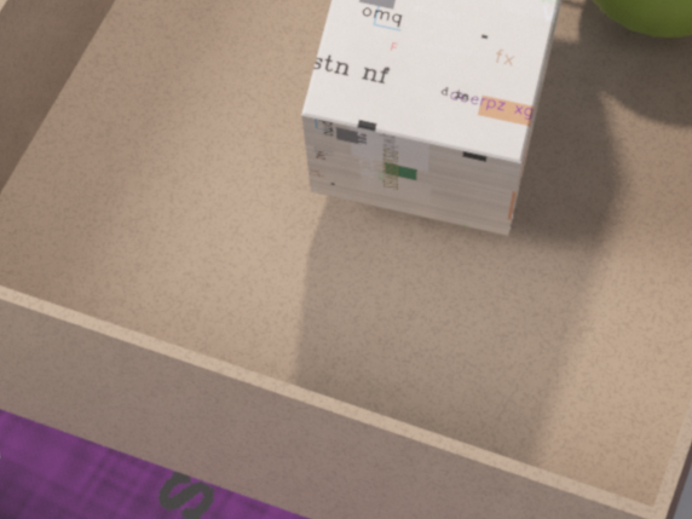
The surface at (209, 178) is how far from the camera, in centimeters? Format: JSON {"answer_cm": 72.2}
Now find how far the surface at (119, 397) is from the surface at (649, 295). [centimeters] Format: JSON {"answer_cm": 18.5}
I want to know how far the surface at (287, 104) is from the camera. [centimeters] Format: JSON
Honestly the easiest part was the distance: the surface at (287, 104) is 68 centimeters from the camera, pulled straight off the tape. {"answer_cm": 68}
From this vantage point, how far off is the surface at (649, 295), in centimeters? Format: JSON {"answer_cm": 63.7}
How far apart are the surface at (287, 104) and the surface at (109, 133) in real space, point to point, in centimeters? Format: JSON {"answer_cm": 6}
